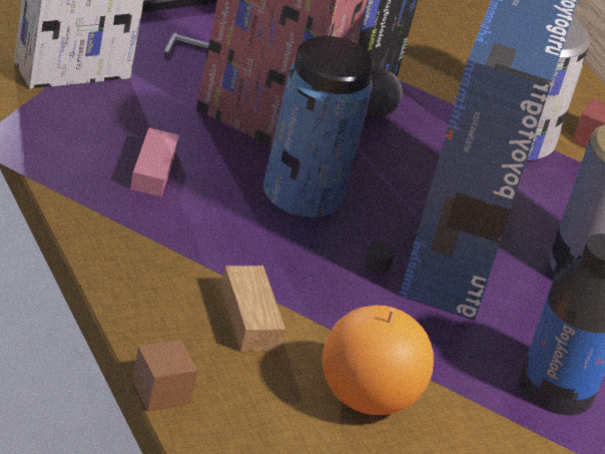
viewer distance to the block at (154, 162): 1.52 m.
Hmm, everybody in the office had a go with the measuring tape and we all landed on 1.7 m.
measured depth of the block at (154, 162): 1.7 m.
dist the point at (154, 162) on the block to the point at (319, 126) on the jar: 0.15 m.
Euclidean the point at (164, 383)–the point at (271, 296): 0.15 m.
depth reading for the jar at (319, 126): 1.65 m.
